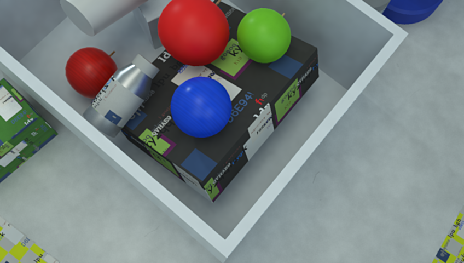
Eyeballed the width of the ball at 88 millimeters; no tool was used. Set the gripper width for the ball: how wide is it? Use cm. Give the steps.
Distance ≈ 50.2 cm
Edge pixels: (170, 106), (231, 106)
Apparent span = 231 − 170 = 61 px
Focal length ≈ 480 px
Actual span = distance × apparent span / focal length = 50.2 × 61 / 480 = 6.4 cm
